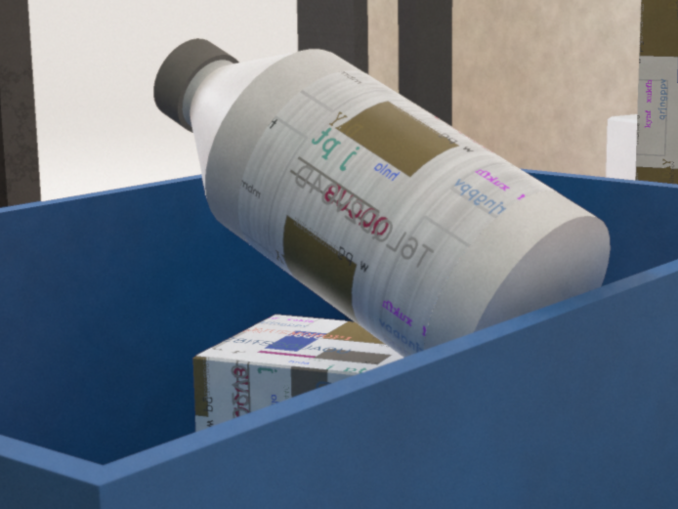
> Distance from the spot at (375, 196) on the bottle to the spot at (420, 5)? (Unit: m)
2.08 metres
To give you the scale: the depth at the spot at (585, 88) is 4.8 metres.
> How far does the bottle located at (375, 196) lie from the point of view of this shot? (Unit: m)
0.434 metres
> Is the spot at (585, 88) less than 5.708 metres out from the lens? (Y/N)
Y
